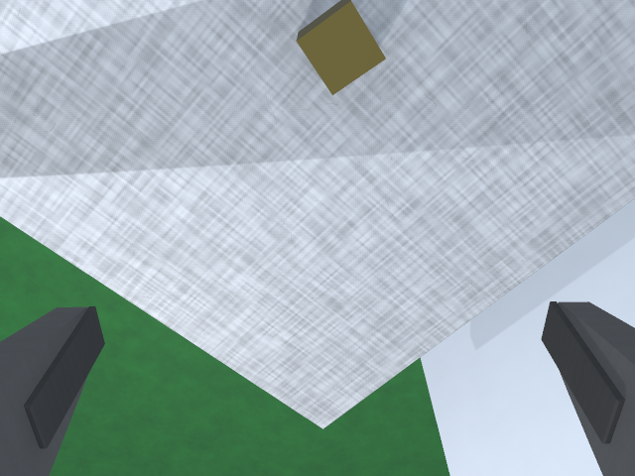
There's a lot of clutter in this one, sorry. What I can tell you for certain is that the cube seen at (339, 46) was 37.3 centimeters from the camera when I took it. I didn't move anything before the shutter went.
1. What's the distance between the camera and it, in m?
0.373 m
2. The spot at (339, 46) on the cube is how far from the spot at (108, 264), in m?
0.307 m
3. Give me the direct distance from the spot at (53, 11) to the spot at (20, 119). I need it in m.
0.097 m
